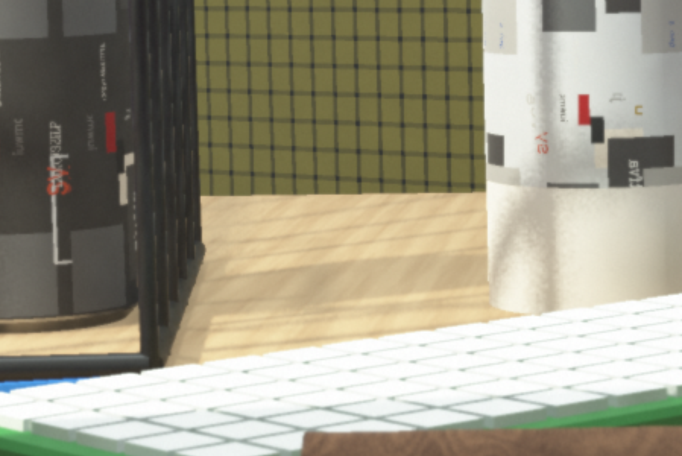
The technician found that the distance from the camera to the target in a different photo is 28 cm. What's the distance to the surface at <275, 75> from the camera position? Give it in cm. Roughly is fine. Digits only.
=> 407
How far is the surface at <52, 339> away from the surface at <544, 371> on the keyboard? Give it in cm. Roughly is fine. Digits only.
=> 23
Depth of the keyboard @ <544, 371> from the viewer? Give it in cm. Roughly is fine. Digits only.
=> 76
